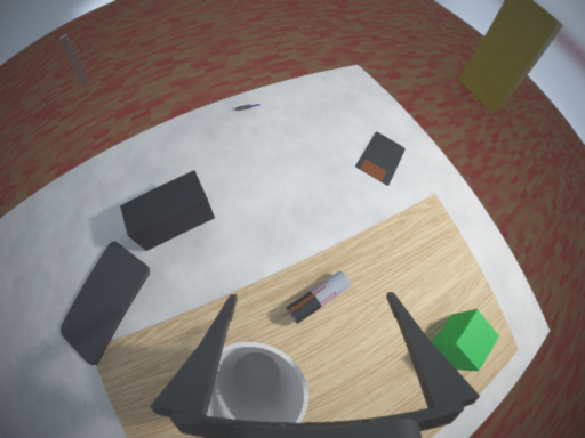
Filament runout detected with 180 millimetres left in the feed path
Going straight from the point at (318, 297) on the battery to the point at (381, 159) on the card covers 221 millimetres.
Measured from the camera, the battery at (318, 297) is 264 millimetres away.
